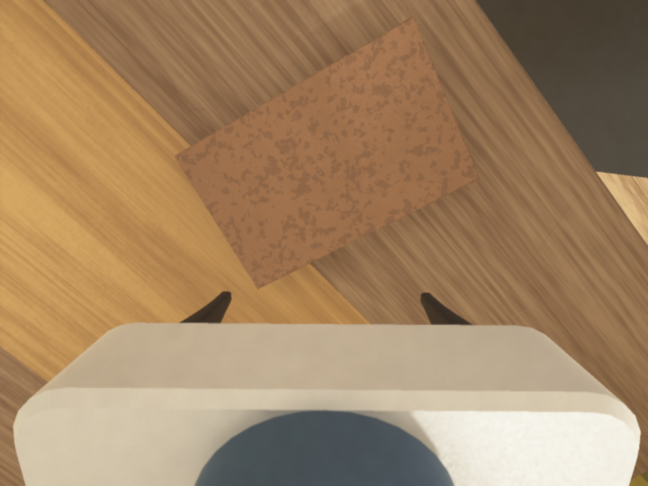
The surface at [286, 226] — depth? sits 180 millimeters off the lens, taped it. 180 millimeters
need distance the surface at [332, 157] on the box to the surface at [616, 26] about 384 millimeters
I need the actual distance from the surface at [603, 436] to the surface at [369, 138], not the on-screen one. about 139 millimeters
